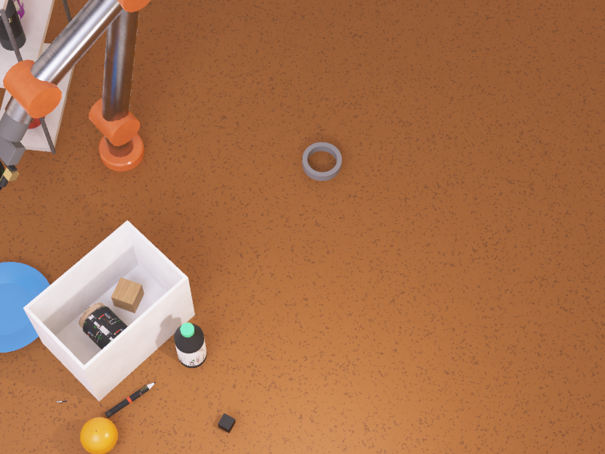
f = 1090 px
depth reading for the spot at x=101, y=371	237 centimeters
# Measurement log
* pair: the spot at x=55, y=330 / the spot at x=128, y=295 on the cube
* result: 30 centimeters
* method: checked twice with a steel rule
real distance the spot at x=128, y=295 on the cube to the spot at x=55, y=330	30 centimeters
